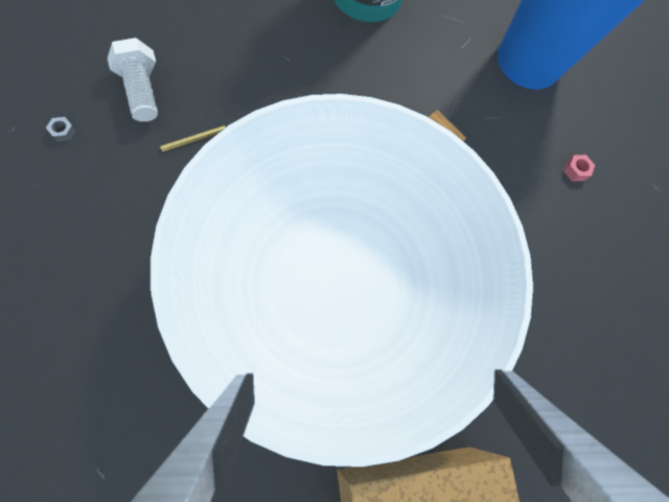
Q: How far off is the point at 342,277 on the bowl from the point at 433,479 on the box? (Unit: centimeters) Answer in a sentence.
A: A straight line from the point at 433,479 on the box to the point at 342,277 on the bowl would be 12 cm long.
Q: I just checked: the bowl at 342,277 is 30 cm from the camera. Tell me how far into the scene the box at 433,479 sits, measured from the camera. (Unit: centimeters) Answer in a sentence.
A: The box at 433,479 has a depth from the camera of 22.3 cm.
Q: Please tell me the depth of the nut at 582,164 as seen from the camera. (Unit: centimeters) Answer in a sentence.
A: The nut at 582,164 sits 35 cm from the camera.
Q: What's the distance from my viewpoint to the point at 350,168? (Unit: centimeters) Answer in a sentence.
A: The depth of the point at 350,168 is 30.2 cm.
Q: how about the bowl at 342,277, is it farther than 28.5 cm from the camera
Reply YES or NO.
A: YES
